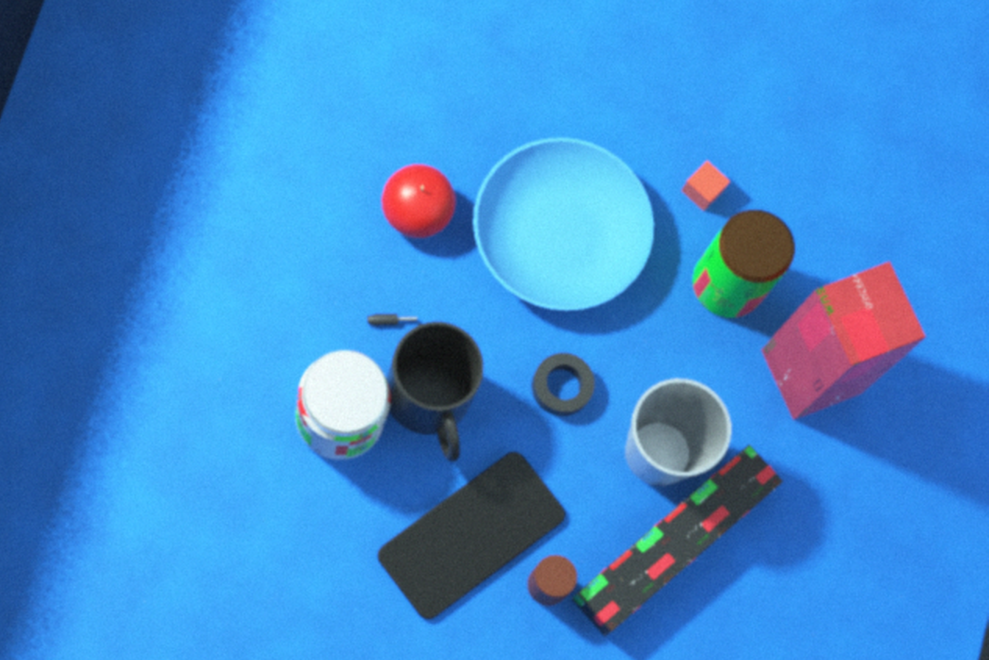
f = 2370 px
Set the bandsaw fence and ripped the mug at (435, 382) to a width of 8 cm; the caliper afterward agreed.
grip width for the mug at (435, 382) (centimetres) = 8
